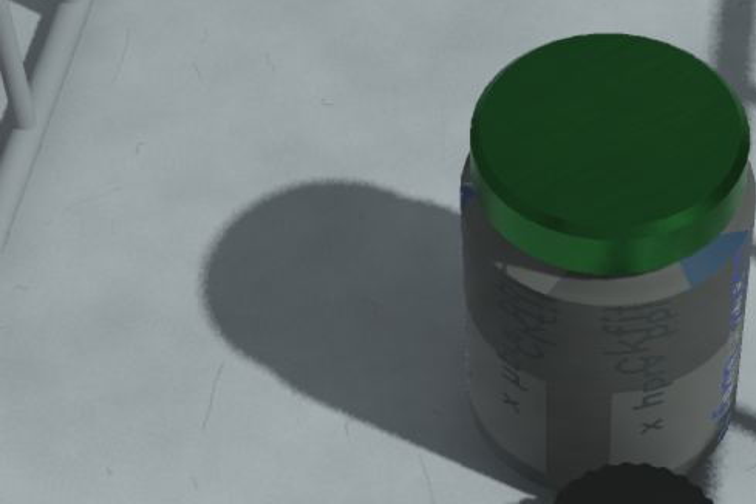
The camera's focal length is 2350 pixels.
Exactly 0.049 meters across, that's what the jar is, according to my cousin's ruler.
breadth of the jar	0.049 meters
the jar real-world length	0.077 meters
